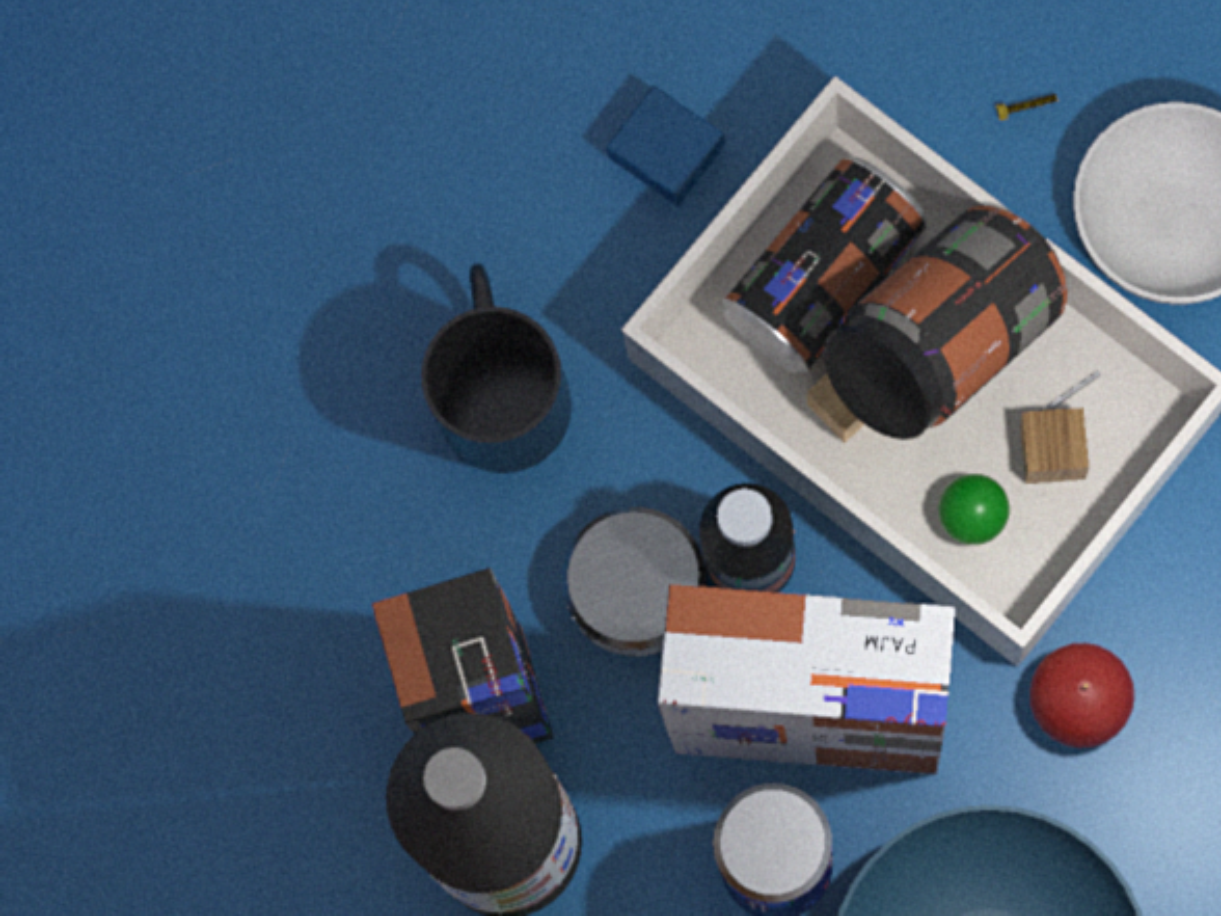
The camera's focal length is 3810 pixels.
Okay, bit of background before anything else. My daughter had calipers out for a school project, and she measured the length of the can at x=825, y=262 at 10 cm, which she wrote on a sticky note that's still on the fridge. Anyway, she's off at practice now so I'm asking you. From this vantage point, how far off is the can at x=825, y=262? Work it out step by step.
Real size: about 10.0 cm (as stated)
Endpoints: (757, 346), (893, 181)
Size in pixels = sqrt((893 - 757)^2 + (346 - 181)^2) = 214 px
Depth = focal length * real size / size in pixels = 3810 * 10.0 / 214 = 178.0 cm
